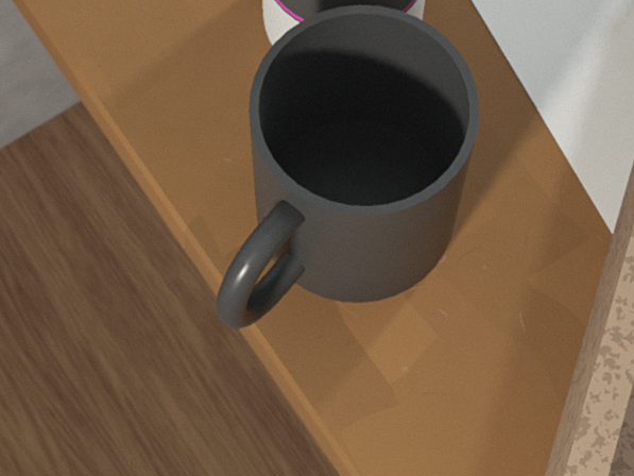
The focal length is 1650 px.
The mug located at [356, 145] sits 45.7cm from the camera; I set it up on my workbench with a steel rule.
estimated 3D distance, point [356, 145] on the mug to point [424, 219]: 6.5cm
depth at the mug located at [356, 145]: 45.7cm
